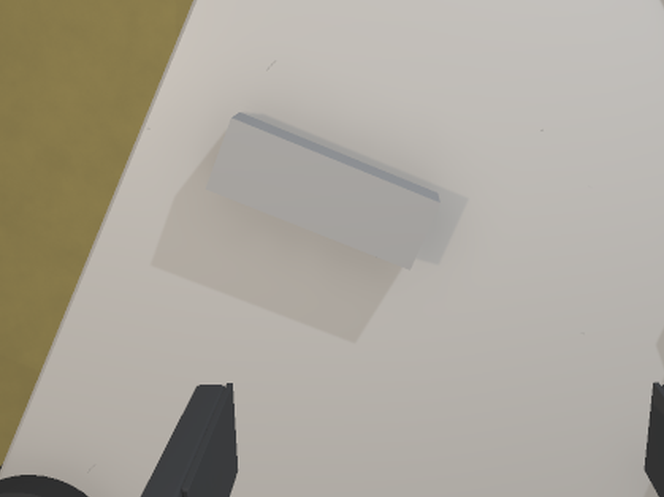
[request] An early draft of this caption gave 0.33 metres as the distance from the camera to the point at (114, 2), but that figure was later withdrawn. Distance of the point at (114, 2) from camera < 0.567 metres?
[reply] no
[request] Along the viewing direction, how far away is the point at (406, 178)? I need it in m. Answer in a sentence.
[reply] The z-distance from the camera to the point at (406, 178) is 0.39 metres.
